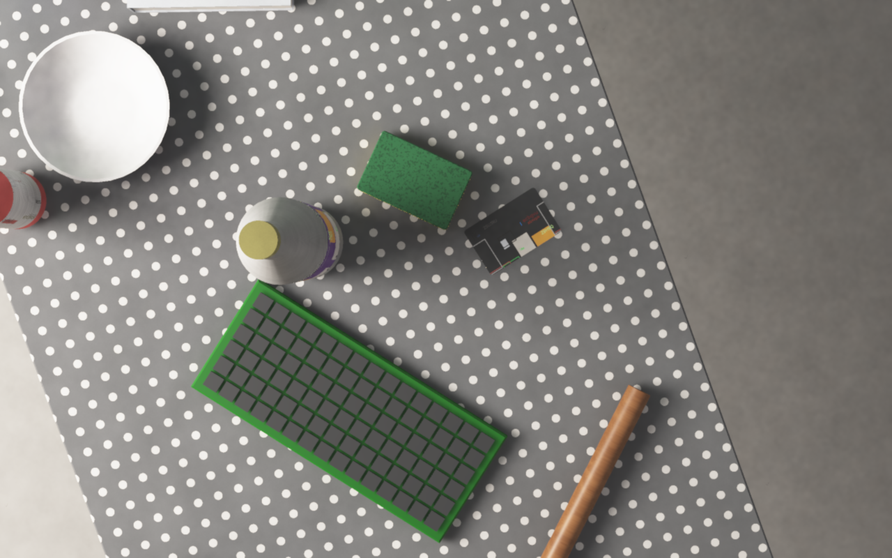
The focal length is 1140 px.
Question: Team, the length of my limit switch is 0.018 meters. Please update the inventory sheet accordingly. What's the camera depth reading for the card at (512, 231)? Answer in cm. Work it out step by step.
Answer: Real size ≈ 8.4 cm
Edge pixels: (477, 253), (547, 209)
Size in the image = √((547 - 477)² + (253 - 209)²) = 83 px
Distance from the camera = focal length · real size / size in the image = 1140 · 8.4 / 83 = 115.4 cm
